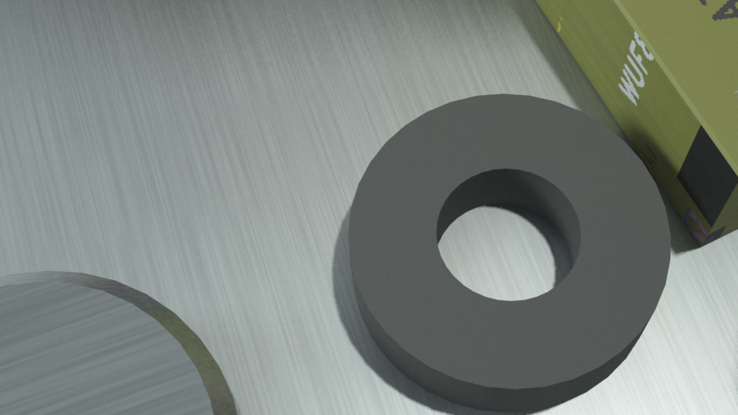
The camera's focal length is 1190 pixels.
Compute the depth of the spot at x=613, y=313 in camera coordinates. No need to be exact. 26 cm.
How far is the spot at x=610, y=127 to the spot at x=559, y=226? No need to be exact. 3 cm.
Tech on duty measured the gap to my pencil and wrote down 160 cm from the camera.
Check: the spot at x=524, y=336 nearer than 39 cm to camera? Yes.
